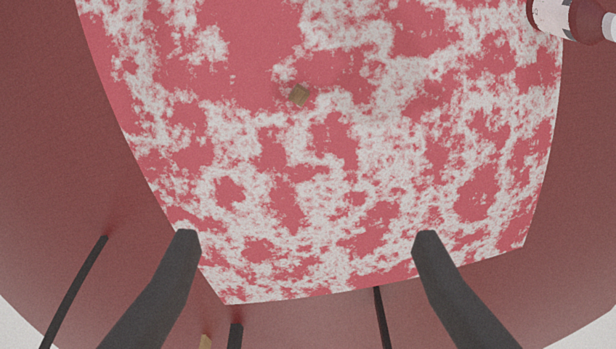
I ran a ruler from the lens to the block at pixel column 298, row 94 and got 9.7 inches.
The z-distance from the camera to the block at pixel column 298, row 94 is 9.7 inches.
